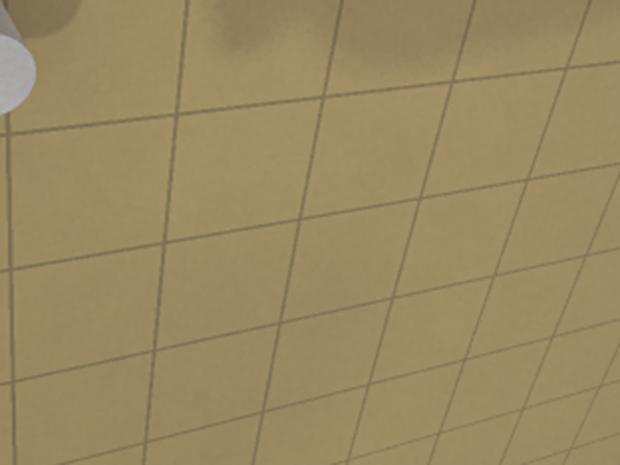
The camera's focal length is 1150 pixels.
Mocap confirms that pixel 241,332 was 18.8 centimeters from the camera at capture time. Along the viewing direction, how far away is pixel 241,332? That's 18.8 centimeters.
